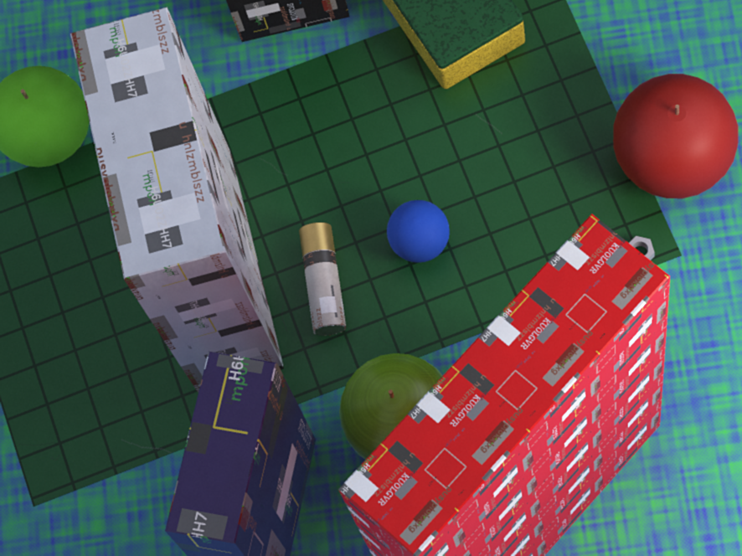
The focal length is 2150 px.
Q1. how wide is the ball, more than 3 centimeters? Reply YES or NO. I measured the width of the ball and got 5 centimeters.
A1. YES

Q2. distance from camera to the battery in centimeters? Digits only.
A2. 177

